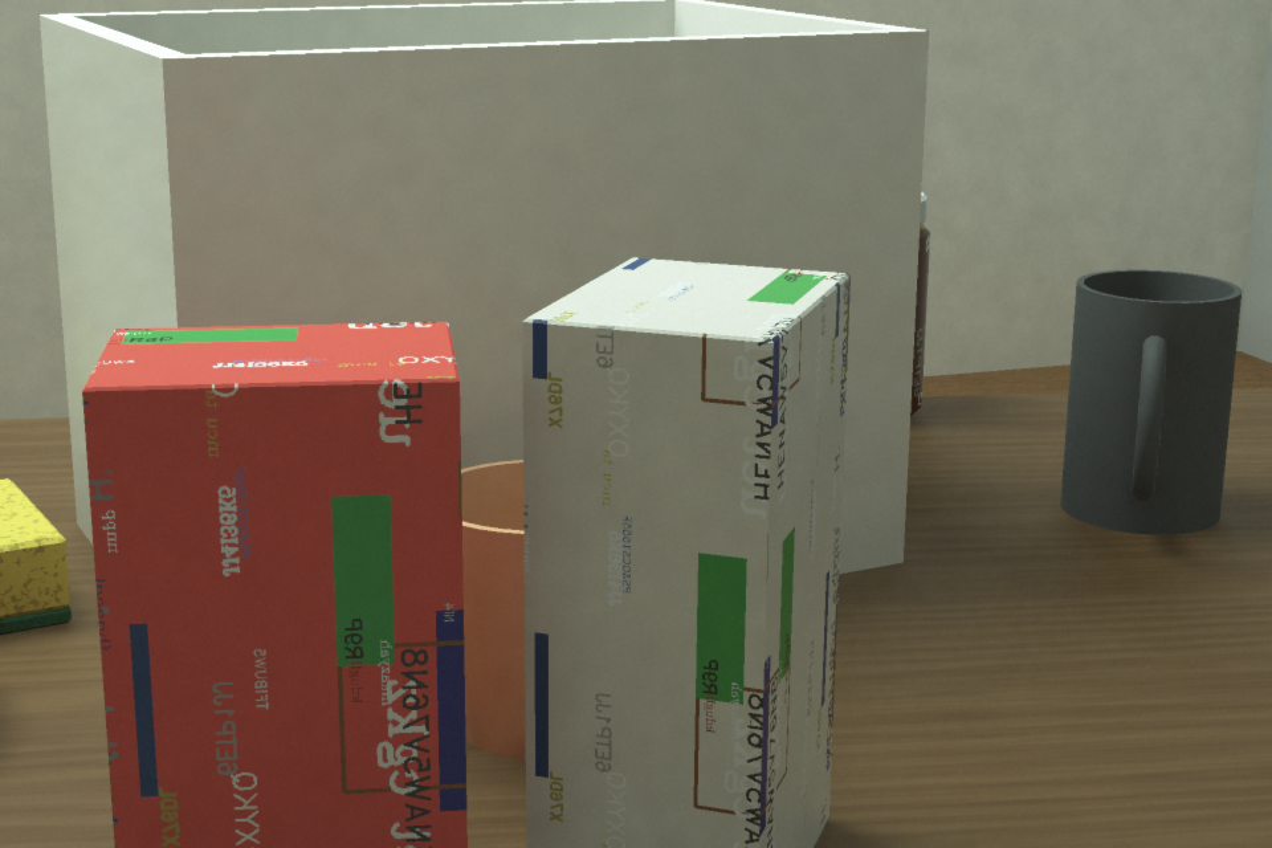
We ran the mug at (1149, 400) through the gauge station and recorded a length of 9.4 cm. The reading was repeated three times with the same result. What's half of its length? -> 4.7 cm
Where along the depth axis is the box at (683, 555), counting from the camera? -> 37.4 cm
